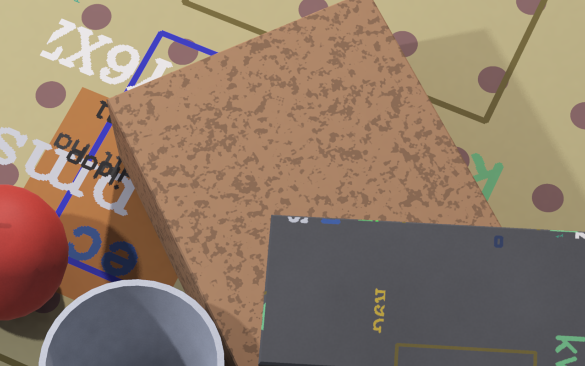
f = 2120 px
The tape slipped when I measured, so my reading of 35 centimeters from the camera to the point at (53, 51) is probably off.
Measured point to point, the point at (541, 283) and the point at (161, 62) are 40.7 centimeters apart.
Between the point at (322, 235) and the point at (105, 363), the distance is 28.1 centimeters.
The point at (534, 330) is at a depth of 71.6 centimeters.
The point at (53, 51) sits 109.3 centimeters from the camera.
